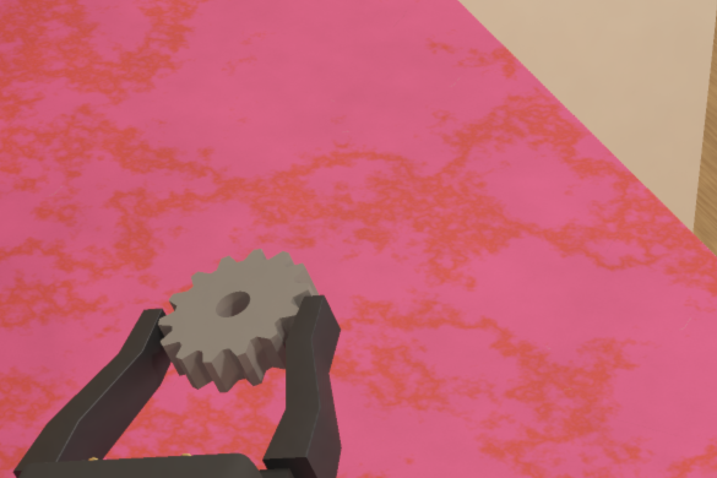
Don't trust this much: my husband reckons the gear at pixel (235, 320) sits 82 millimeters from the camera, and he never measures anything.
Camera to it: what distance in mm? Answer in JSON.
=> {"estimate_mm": 827}
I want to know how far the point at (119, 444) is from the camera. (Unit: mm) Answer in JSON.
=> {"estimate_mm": 1001}
